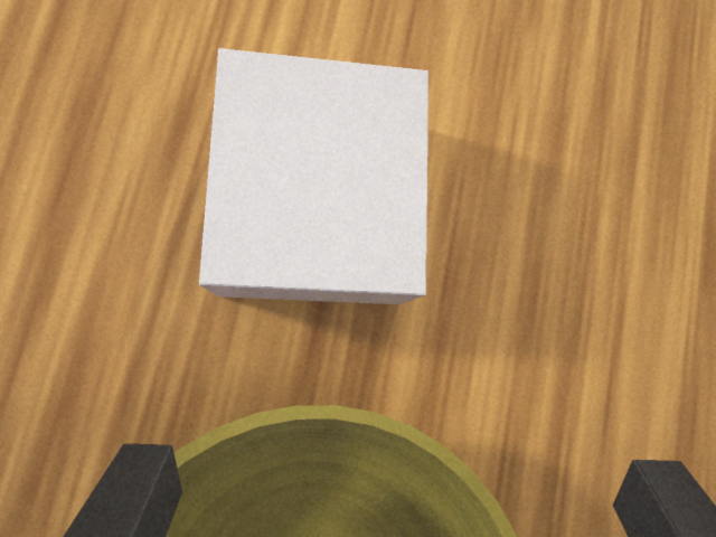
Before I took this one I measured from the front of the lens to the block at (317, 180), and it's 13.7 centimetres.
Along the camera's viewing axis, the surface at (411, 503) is 15.3 centimetres out.
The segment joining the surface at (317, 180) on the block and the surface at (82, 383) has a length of 9.9 centimetres.
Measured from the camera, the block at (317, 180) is 13.7 centimetres away.
